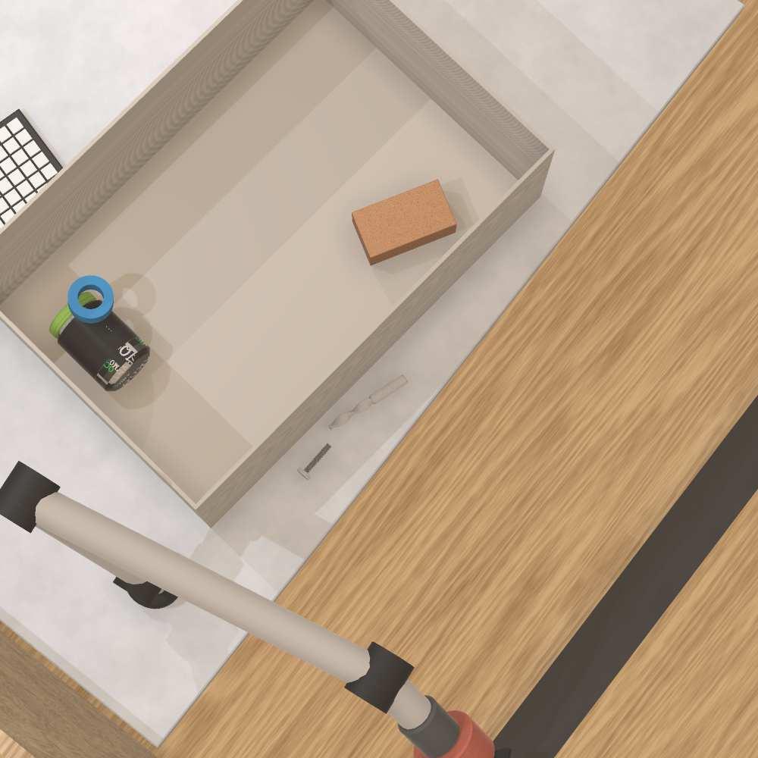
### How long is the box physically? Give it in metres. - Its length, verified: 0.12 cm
0.12 cm can't be right. It looks like about 0.12 m.

